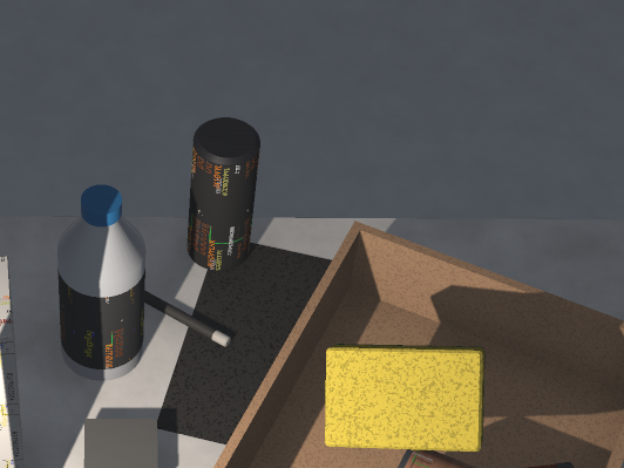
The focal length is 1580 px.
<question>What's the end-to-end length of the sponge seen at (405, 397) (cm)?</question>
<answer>11</answer>
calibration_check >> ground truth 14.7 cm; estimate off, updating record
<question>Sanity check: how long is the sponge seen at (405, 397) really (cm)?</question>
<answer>14.7</answer>
